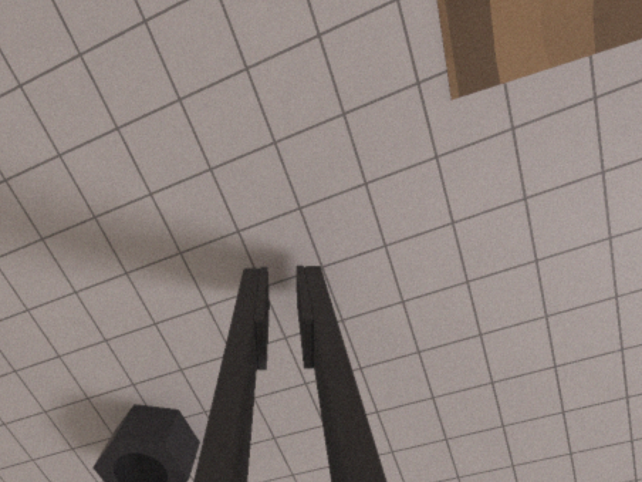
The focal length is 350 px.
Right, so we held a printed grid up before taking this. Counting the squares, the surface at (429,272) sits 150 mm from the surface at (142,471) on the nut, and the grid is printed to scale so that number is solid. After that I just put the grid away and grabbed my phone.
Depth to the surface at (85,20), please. Depth: 98 mm.
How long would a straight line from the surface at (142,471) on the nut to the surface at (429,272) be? Straight line: 150 mm.
